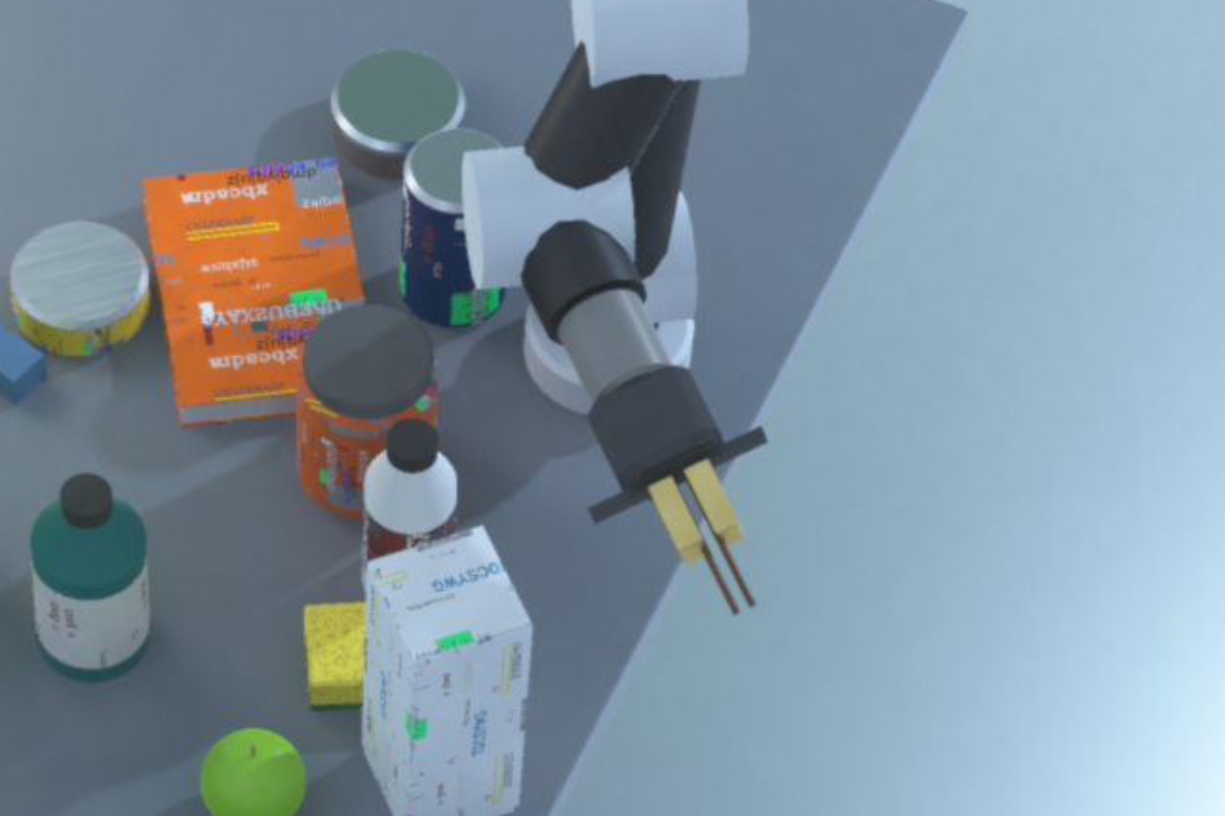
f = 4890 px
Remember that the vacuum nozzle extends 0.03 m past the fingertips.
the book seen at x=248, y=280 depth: 3.02 m
